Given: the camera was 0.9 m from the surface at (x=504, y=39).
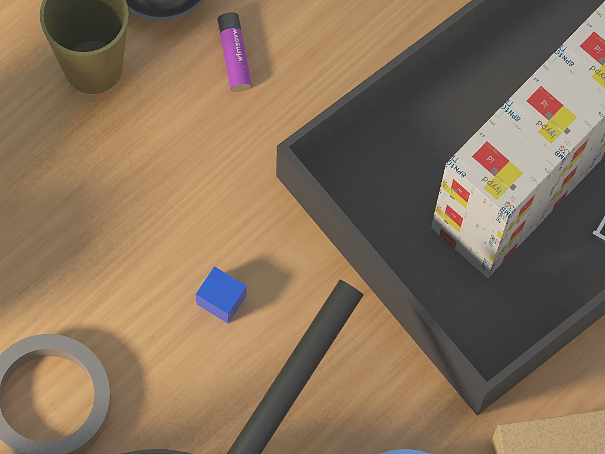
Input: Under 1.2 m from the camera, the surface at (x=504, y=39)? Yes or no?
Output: Yes.
